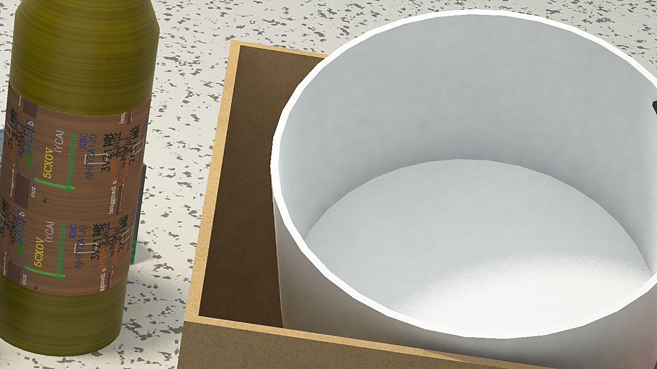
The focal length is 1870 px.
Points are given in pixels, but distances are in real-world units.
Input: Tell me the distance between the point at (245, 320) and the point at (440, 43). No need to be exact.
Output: 24 cm
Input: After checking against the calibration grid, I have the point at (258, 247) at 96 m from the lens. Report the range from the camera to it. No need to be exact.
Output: Roughly 96 cm. The 96 m figure must have the wrong number or unit.
